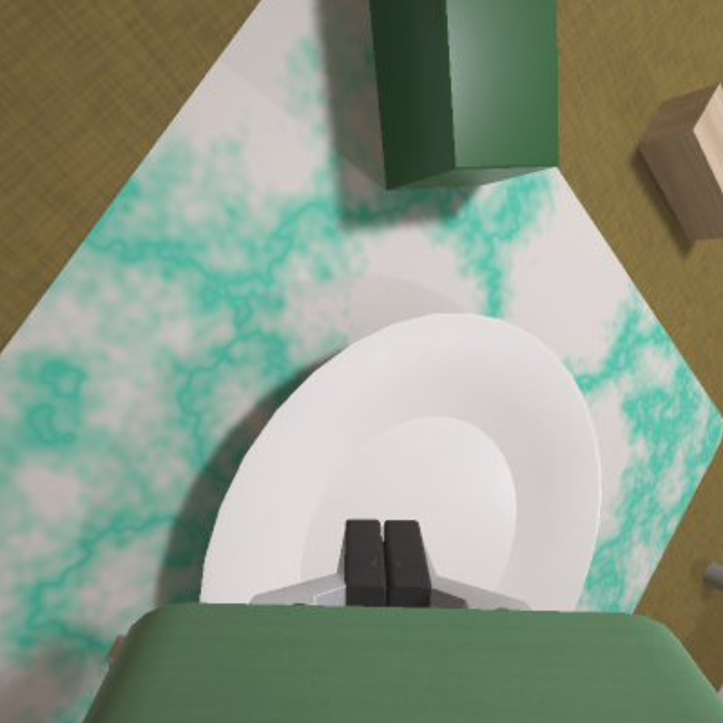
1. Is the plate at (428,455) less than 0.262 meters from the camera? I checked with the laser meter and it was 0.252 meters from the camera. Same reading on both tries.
yes
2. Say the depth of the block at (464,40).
Relative to the camera, the block at (464,40) sits at a depth of 0.191 meters.
